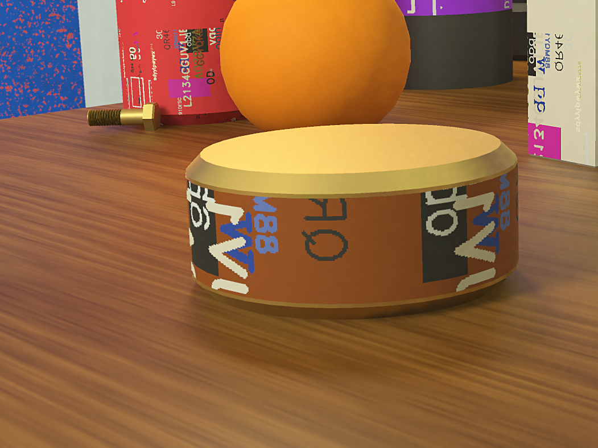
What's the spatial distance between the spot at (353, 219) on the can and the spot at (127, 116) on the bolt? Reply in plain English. Close to 34.3 centimeters.
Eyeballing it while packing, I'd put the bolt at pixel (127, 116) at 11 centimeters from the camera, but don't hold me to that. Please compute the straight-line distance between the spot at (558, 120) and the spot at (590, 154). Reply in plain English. About 2.1 centimeters, straight-line.
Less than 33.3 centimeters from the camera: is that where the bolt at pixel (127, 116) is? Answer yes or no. No.
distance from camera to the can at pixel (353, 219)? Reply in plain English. Looks like 31.3 centimeters.
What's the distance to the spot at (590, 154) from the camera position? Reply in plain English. Somewhere near 49.6 centimeters.
